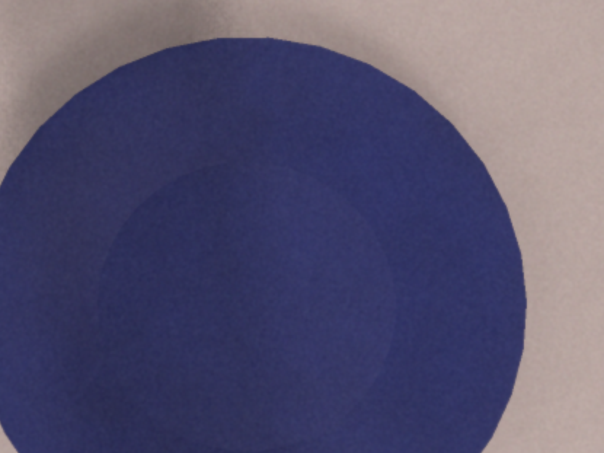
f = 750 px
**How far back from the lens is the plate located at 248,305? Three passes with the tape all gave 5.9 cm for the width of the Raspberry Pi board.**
32 cm

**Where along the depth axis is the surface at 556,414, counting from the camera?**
33.9 cm

